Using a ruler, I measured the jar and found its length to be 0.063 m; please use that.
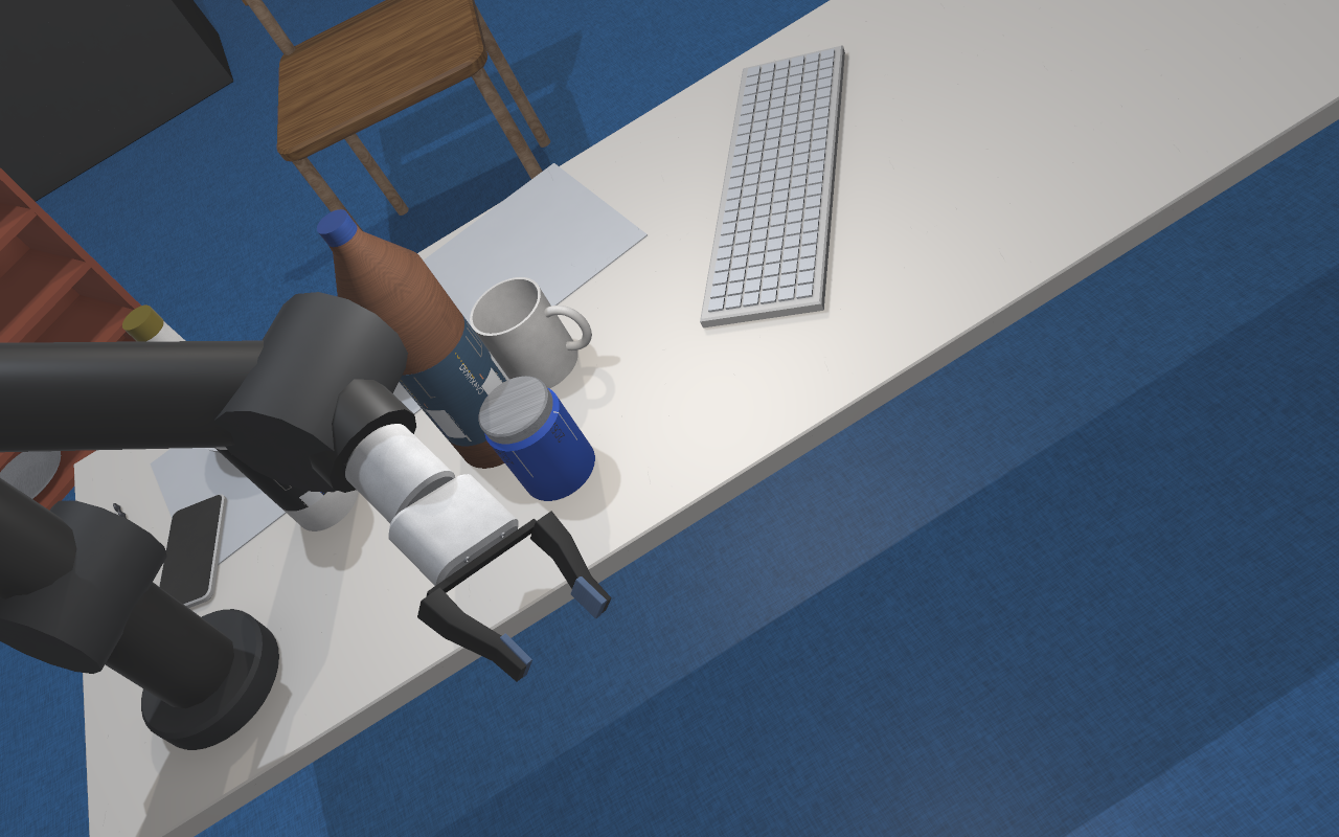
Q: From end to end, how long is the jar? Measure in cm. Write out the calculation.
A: Real size = 6.3 cm, as given
No estimate is needed, so the answer is 6.3 cm.
